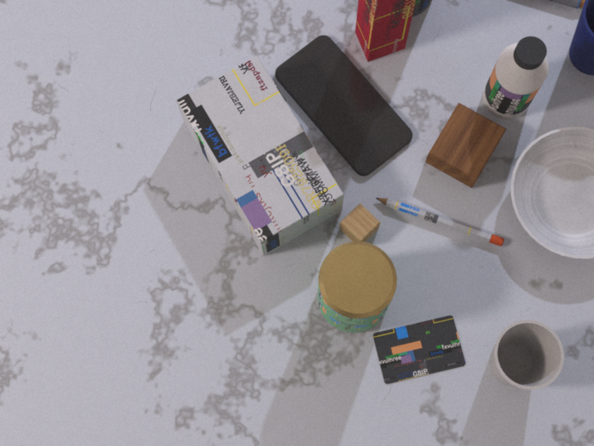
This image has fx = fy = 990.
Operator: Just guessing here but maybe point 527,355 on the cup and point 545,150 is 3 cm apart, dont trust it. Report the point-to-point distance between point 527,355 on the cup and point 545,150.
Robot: 21.8 cm
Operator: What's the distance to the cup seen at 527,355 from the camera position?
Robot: 102 cm
